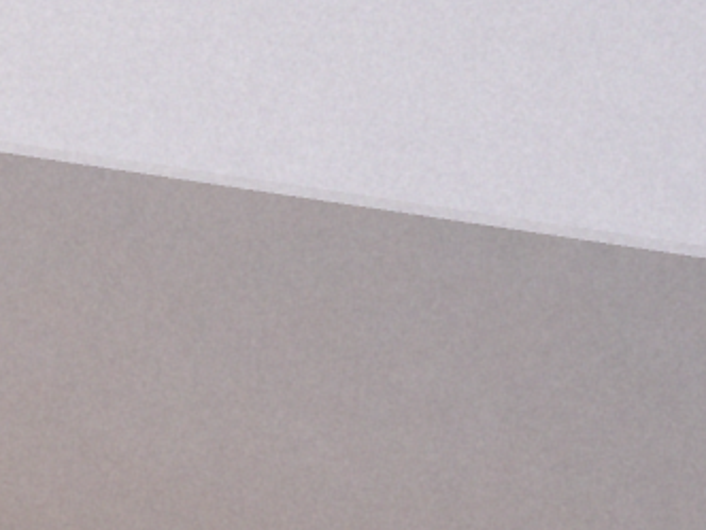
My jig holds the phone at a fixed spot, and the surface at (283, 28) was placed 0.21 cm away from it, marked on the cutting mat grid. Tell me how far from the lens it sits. Roughly 0.213m. The 0.21 cm figure must have the wrong number or unit.
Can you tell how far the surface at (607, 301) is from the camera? Roughly 0.187m from the viewpoint.
